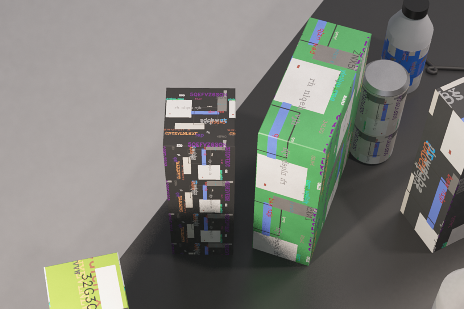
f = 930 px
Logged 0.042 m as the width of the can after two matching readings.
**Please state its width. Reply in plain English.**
0.042 m

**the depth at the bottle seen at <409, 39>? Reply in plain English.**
It's 0.935 m away.

